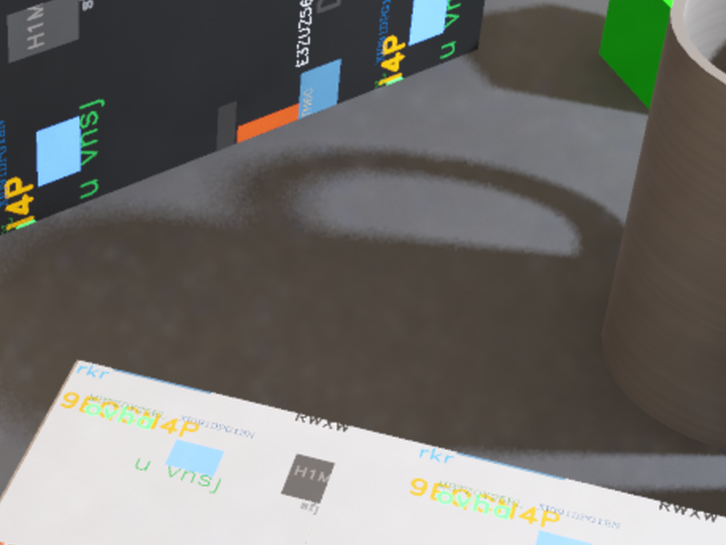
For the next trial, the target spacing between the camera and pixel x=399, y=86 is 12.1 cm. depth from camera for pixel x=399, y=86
I'd say 62.2 cm.
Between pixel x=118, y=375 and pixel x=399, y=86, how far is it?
They're about 27.7 cm apart.
